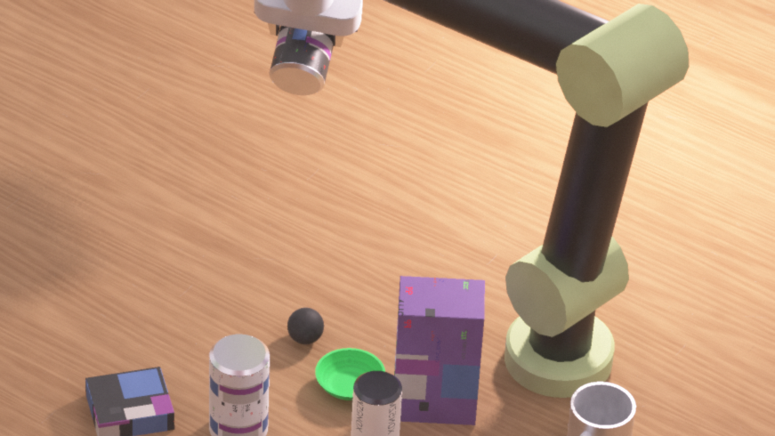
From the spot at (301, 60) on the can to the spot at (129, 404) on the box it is 0.46 m.
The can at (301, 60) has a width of 0.07 m.
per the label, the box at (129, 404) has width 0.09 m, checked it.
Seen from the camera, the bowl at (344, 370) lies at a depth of 3.69 m.
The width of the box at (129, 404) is 0.09 m.
